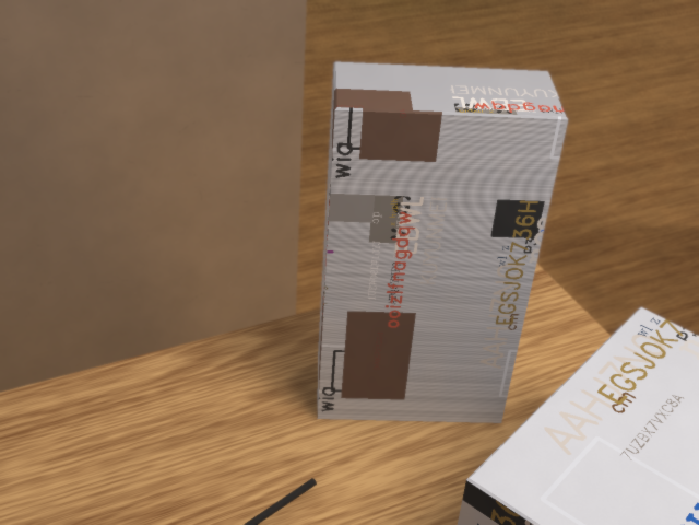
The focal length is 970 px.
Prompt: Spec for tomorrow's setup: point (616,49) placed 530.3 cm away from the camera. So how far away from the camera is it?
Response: About 253.9 cm from the camera.

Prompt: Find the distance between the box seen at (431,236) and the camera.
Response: Around 39.4 cm.

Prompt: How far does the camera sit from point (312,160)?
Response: Point (312,160) sits about 200.8 cm away.

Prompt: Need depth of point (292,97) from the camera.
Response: Somewhere near 86.3 cm.

